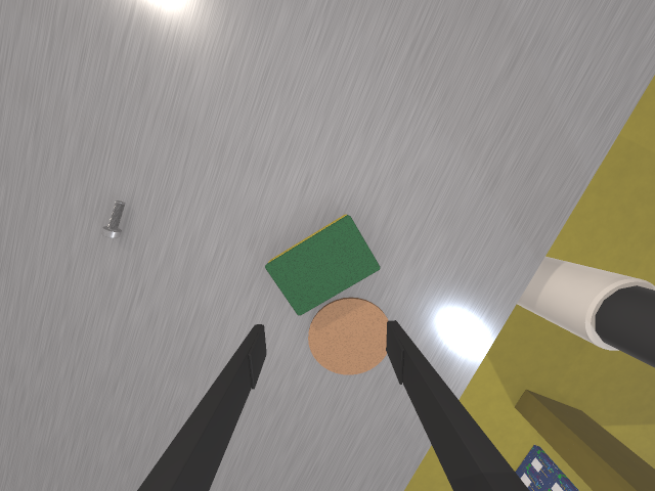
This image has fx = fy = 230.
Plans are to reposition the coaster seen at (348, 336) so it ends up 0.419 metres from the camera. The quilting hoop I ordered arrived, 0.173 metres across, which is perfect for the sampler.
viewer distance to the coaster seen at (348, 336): 0.278 metres
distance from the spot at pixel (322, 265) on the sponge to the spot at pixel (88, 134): 0.276 metres
